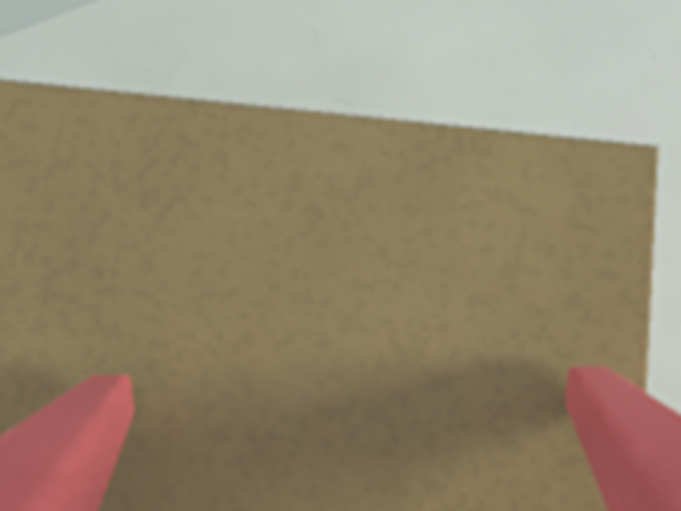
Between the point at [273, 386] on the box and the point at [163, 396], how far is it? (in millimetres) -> 19
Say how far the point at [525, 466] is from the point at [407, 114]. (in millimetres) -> 112
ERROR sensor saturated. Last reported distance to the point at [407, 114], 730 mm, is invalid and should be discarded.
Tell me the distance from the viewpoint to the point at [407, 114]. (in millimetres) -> 218
